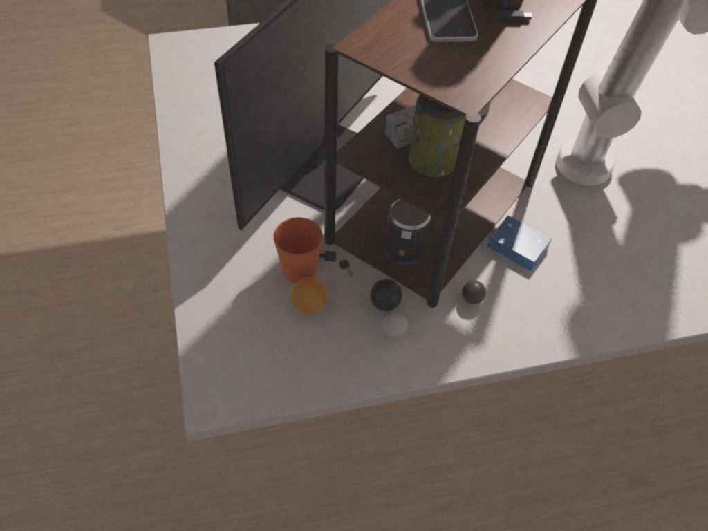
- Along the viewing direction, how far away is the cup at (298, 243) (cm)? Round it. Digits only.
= 130
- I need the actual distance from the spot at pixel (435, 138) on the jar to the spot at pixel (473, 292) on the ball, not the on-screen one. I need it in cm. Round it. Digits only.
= 30
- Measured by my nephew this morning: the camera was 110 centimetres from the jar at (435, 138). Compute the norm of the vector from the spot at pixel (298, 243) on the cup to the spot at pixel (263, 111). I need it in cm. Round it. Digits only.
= 27
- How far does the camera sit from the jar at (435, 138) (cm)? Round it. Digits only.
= 110
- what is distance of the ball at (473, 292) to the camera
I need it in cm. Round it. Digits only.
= 126
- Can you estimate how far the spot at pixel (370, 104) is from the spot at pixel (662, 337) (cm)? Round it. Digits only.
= 79
